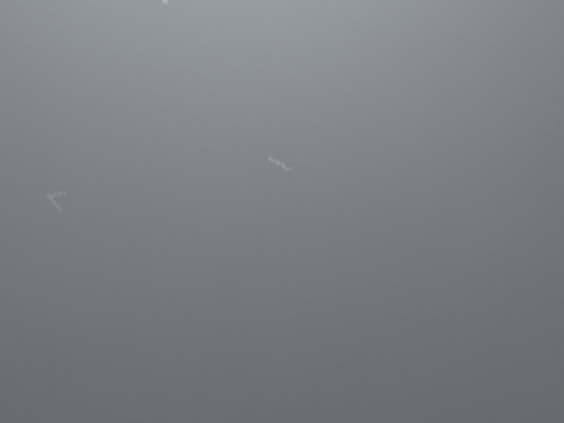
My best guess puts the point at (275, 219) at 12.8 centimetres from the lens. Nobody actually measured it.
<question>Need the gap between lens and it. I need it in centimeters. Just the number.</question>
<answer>16.1</answer>
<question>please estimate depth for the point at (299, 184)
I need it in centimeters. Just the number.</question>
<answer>16.1</answer>
